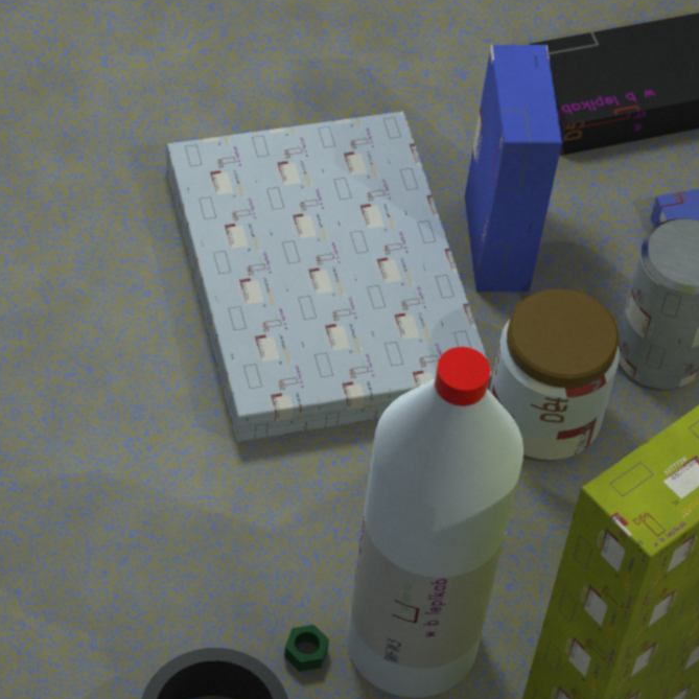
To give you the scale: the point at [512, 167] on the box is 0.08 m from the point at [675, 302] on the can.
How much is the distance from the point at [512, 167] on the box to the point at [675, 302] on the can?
0.08 m
